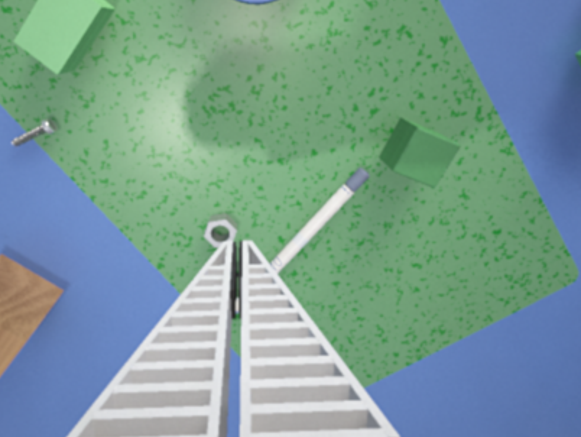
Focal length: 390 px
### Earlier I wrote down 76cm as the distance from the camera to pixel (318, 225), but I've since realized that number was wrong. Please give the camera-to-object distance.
Measured from the camera, pixel (318, 225) is 26cm away.

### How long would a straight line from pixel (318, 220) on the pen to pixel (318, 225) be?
Between pixel (318, 220) on the pen and pixel (318, 225), the distance is 0.3cm.

